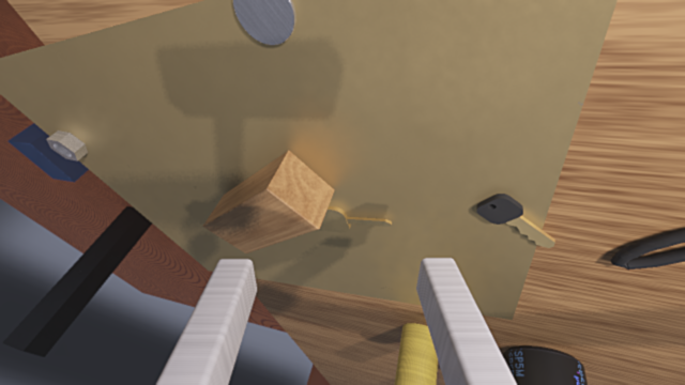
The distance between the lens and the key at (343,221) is 21 centimetres.
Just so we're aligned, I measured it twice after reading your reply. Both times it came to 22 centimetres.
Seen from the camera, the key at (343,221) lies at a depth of 22 centimetres.
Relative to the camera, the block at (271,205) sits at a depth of 17 centimetres.
